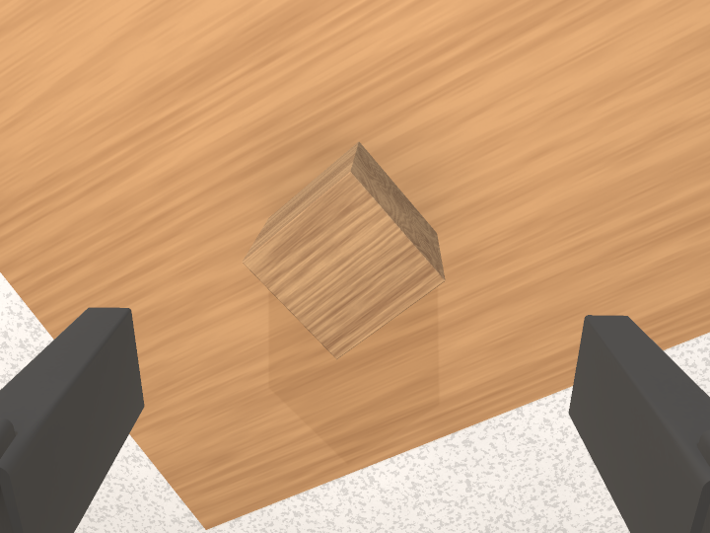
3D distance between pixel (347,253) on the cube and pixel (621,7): 126 millimetres
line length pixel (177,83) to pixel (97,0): 39 millimetres
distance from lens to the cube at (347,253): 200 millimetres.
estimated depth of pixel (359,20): 217 millimetres
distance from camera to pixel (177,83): 229 millimetres
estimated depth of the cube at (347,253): 200 millimetres
